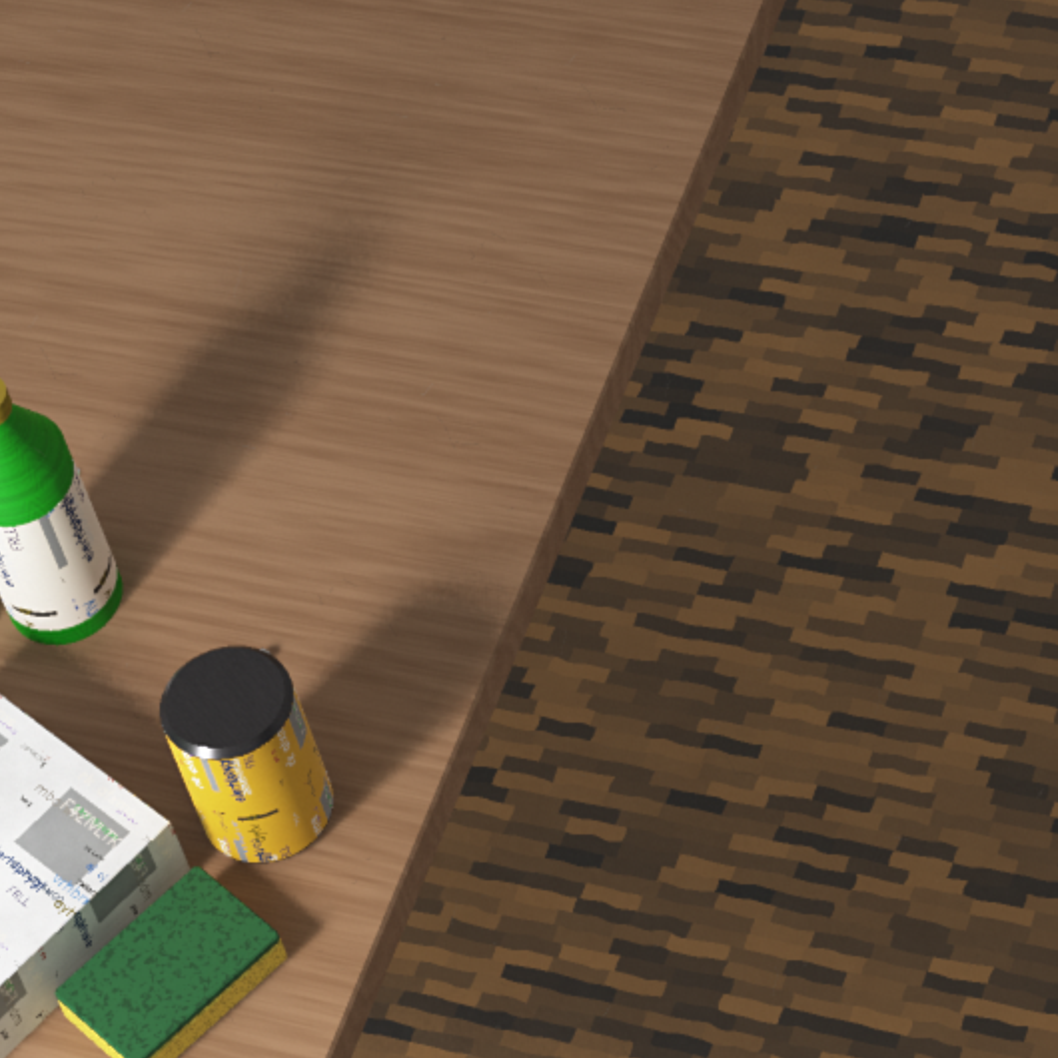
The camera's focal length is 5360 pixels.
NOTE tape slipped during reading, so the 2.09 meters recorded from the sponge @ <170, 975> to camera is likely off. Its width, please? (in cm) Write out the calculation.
Depth ≈ 288.5 cm
Opposite edges: (128, 926), (214, 1021)
Size in the image = √((214 - 128)² + (1021 - 926)²) = 128 px
True size = depth · size in the image / focal length = 288.5 · 128 / 5360 = 6.9 cm
